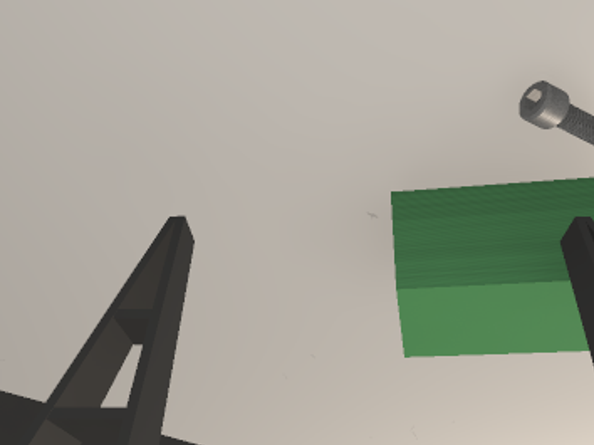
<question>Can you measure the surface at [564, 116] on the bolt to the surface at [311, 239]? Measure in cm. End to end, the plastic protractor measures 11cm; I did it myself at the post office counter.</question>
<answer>8.3cm</answer>
